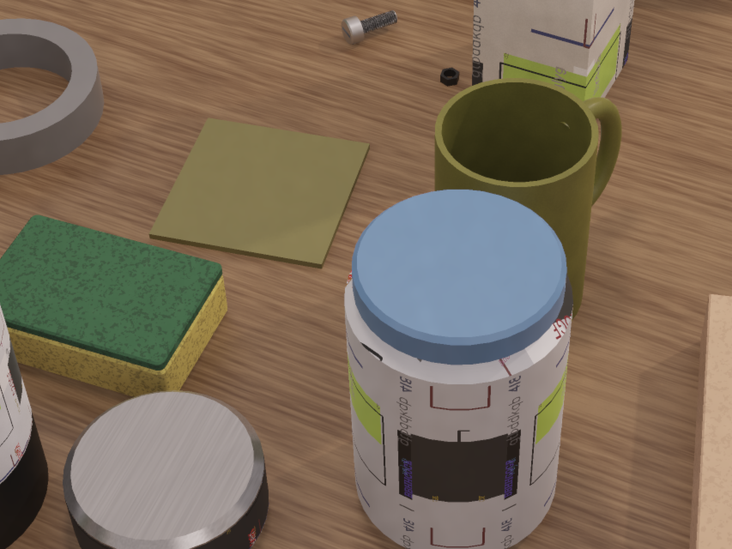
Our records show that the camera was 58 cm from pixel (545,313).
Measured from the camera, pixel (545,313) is 58 cm away.
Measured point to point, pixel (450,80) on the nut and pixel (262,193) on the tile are 13.3 cm apart.
